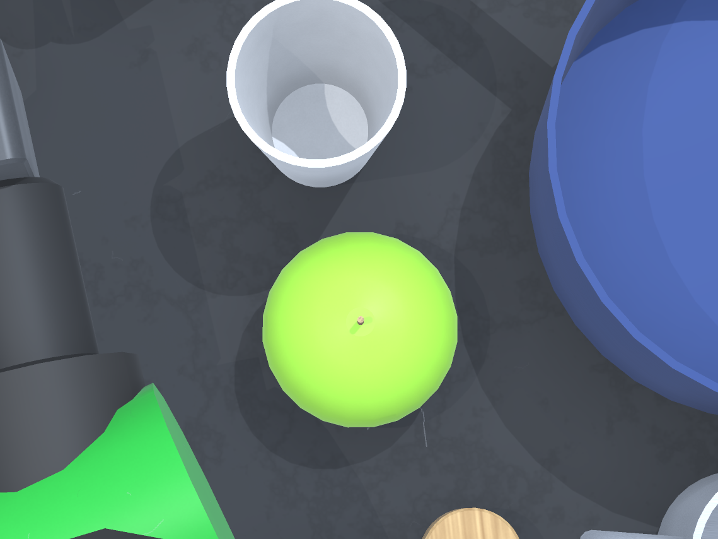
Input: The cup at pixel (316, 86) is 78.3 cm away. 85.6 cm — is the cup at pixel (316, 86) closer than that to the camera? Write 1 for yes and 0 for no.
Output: 1
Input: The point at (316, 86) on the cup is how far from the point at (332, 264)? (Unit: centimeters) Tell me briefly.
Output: I get 8.8 cm.
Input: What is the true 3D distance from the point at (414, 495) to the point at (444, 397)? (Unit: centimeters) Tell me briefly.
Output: 3.7 cm
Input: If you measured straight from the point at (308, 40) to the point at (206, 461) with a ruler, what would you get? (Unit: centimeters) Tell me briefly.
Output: It comes to 15.5 cm.
